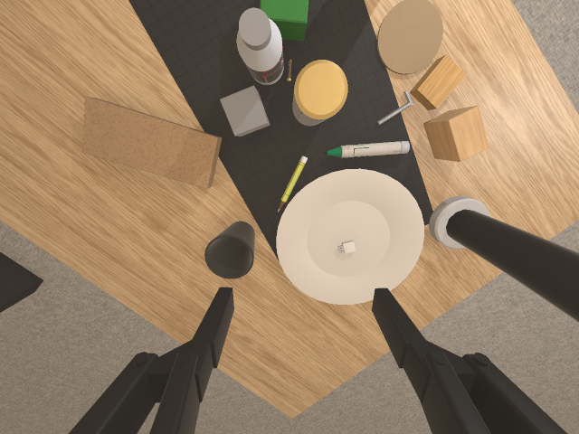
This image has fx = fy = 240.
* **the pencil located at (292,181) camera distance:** 38.5 cm.
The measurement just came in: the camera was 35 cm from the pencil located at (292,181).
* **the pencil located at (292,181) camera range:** 35 cm.
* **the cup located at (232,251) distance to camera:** 36.7 cm.
